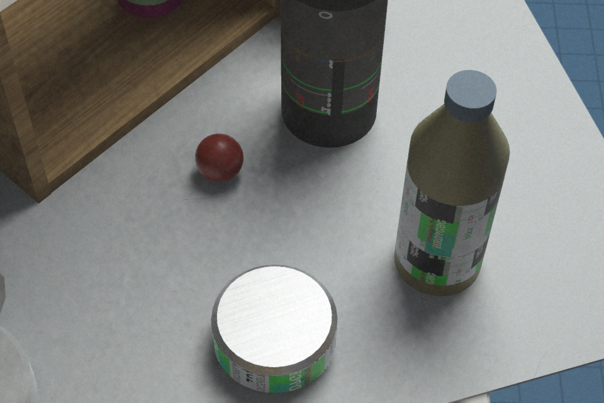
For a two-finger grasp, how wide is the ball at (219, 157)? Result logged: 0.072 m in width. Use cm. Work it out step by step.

True size = 7.2 cm (from the question)
So the width is 7.2 cm.
